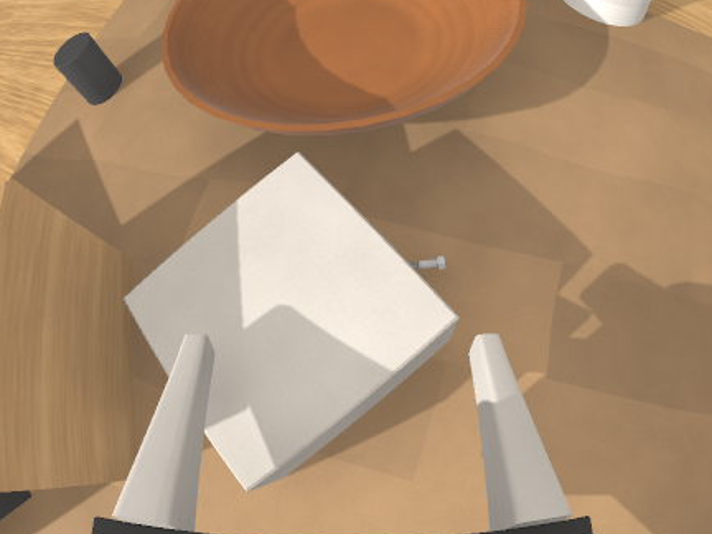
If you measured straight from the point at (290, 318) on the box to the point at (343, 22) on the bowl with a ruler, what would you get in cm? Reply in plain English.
They're about 16.8 centimetres apart.
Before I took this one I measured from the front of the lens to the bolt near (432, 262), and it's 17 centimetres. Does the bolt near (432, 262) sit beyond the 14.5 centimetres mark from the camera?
yes
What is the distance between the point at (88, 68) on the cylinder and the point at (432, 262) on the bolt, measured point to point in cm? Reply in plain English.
It comes to 21.2 centimetres.
